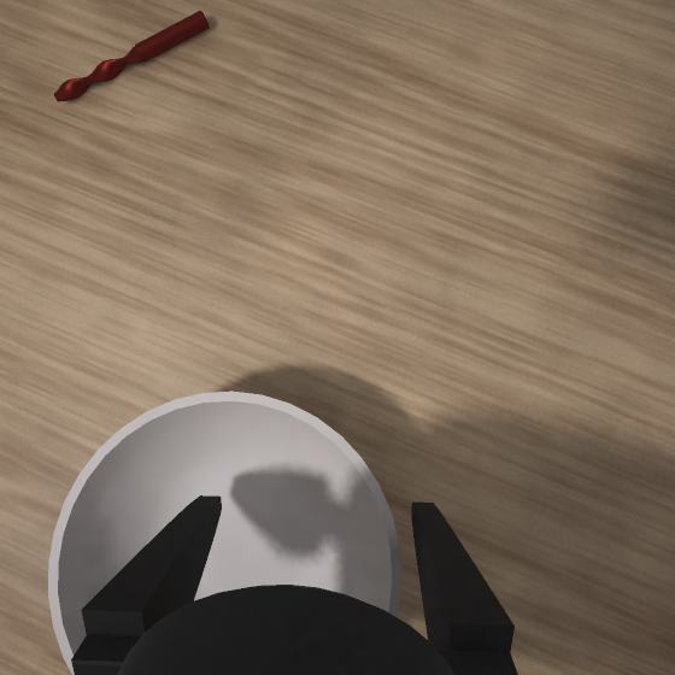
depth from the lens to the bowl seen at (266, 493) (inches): 6
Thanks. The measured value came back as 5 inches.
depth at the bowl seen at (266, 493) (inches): 5
